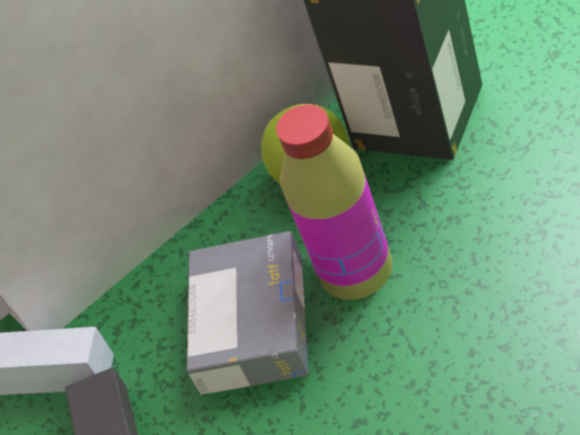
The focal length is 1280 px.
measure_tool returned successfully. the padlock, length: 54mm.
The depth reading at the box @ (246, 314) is 786mm.
